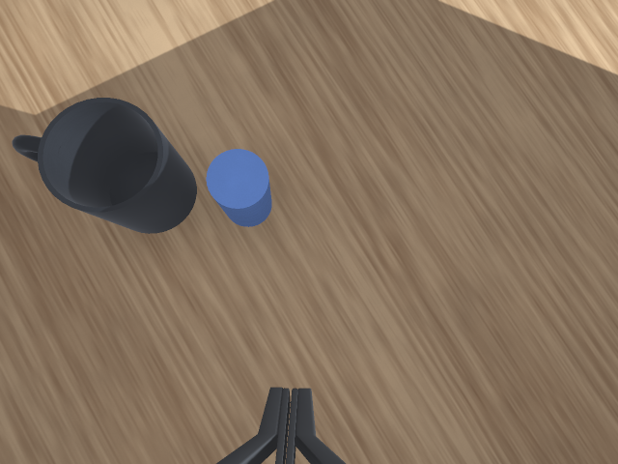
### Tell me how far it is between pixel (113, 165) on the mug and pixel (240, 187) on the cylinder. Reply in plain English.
The distance from pixel (113, 165) on the mug to pixel (240, 187) on the cylinder is 12.8 cm.

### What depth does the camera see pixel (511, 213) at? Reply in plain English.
Along the camera's viewing axis, pixel (511, 213) is 31.9 cm out.

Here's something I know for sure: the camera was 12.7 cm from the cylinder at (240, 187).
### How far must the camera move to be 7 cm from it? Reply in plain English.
That comes to 5.7 cm.

